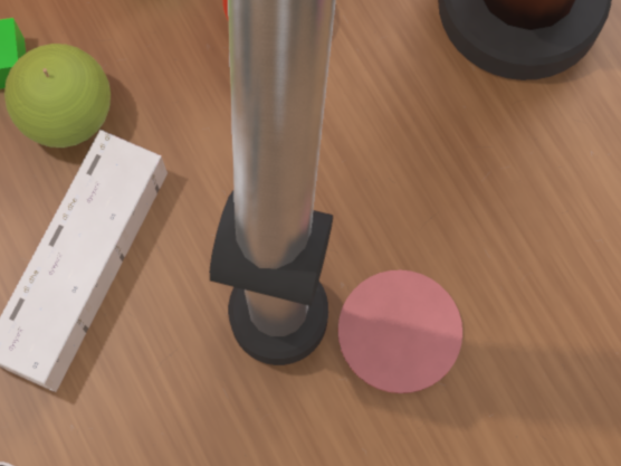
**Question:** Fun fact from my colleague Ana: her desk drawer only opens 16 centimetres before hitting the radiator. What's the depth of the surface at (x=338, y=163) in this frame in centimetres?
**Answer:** 84.1 centimetres.

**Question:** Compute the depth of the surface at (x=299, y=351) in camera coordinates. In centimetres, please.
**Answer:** 76.8 centimetres.

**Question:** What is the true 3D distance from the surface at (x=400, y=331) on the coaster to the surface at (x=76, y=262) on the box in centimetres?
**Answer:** 23.3 centimetres.

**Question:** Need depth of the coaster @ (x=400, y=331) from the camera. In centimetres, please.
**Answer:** 80.2 centimetres.

